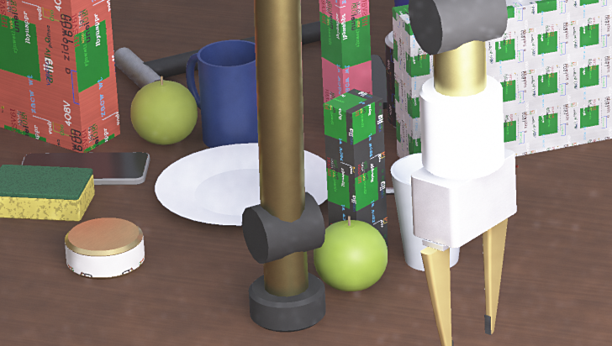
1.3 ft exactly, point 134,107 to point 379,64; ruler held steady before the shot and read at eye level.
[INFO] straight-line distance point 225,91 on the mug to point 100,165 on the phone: 0.6 ft.
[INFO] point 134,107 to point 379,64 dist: 1.3 ft.
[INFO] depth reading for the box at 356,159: 11.9 ft.
